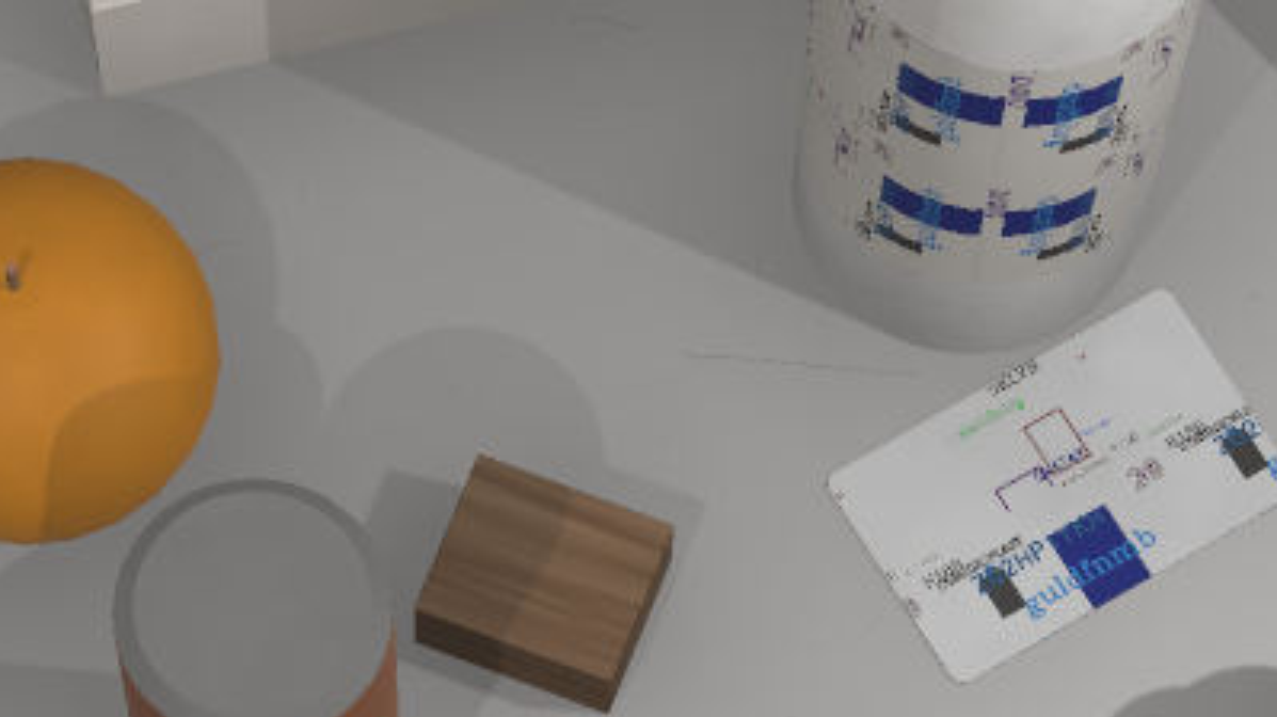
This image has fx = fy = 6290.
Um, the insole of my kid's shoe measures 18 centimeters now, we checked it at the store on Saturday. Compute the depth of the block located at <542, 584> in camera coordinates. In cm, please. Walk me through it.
Physical size: about 4.6 cm
Endpoints: (438, 544), (645, 621)
Apparent size = sqrt((645 - 438)^2 + (621 - 544)^2) = 221 px
Depth = focal length * physical size / apparent size = 6290 * 4.6 / 221 = 130.9 cm
